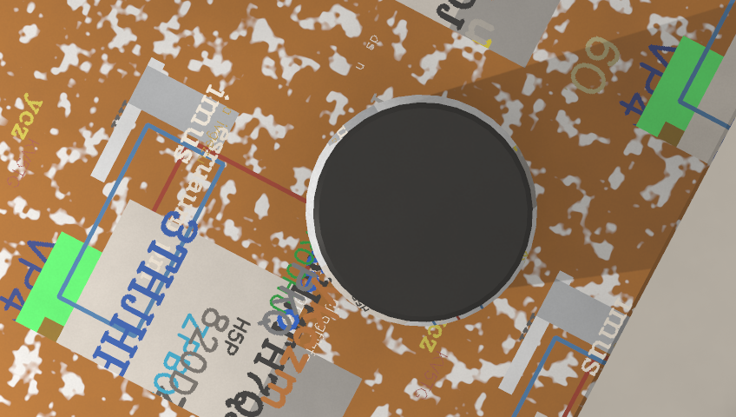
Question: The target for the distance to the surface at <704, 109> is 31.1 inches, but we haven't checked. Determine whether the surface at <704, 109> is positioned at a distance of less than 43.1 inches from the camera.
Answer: Yes

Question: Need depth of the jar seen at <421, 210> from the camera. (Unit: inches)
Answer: 22.9 inches

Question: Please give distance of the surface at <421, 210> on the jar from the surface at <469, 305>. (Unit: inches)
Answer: 1.4 inches

